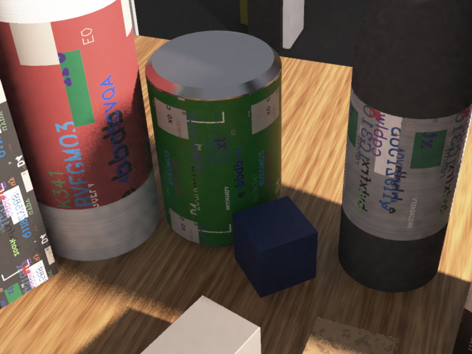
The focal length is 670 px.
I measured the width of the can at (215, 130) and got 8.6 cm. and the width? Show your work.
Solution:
Physical span = 8.6 cm (given)
So the width is 8.6 cm.
